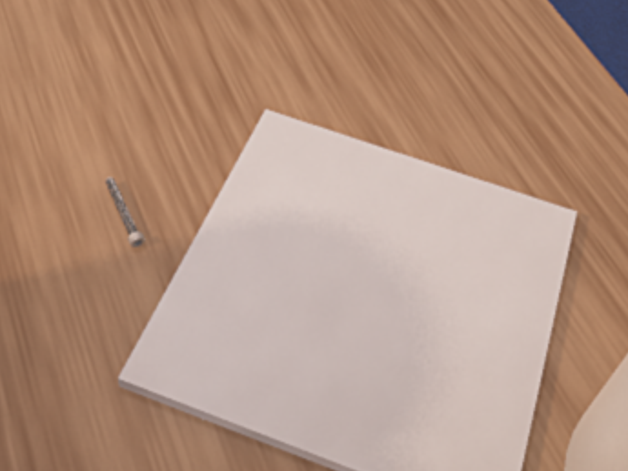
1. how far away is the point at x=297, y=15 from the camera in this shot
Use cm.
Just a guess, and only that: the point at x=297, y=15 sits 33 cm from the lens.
34.4
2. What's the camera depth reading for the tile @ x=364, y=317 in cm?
26.7
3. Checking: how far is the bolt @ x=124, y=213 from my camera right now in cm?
28.1
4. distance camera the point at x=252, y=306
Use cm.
26.6
